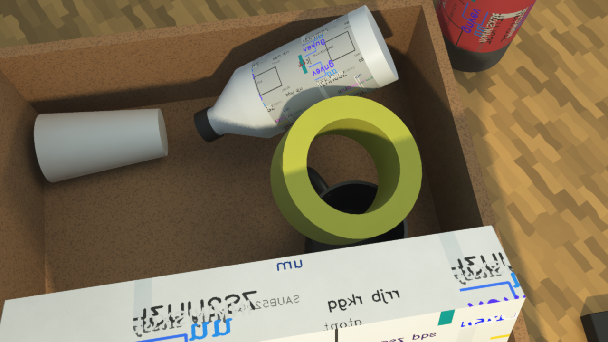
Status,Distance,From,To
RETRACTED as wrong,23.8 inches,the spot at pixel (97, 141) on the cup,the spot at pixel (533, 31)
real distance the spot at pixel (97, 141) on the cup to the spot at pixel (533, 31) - 19 inches
